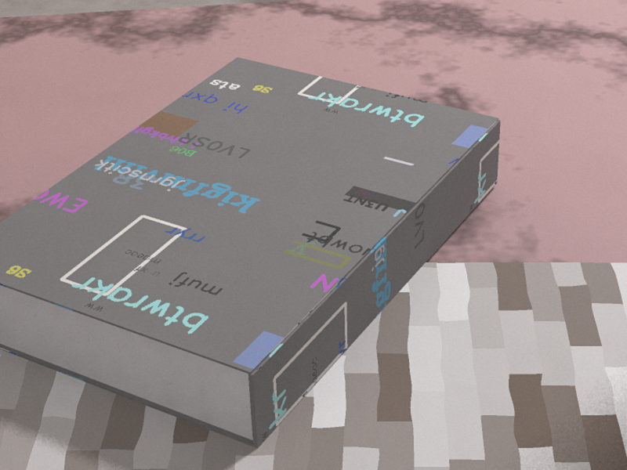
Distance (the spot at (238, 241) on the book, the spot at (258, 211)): 2.4 cm
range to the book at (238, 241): 54.2 cm
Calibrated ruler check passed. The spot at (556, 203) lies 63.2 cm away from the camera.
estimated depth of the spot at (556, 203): 63.2 cm
